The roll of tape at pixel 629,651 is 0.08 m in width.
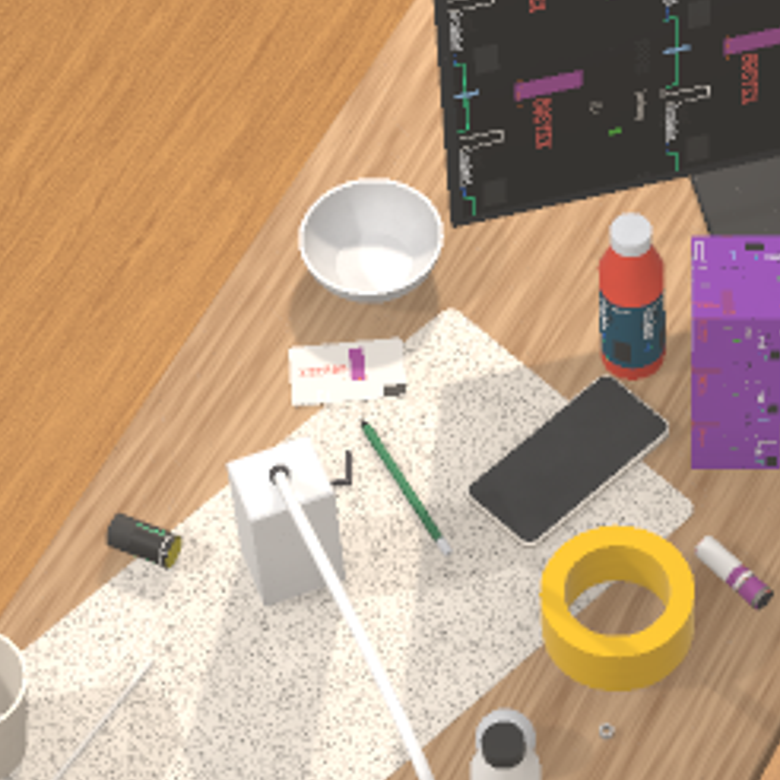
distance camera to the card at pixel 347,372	2.28 m.
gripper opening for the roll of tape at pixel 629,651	0.08 m.
